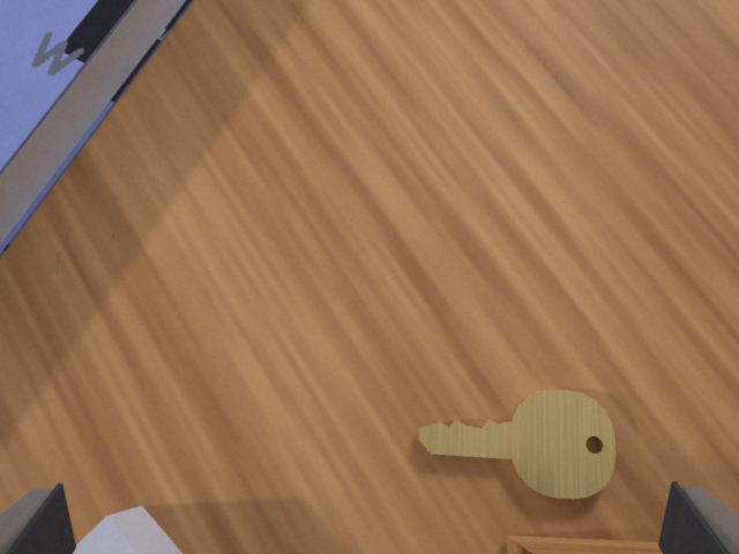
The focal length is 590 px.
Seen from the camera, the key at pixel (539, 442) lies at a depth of 0.14 meters.
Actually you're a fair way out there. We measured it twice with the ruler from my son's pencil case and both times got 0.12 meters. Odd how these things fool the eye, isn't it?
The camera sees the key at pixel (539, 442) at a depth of 0.12 meters.
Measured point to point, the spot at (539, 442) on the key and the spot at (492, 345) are 0.02 meters apart.
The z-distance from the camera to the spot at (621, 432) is 0.12 meters.
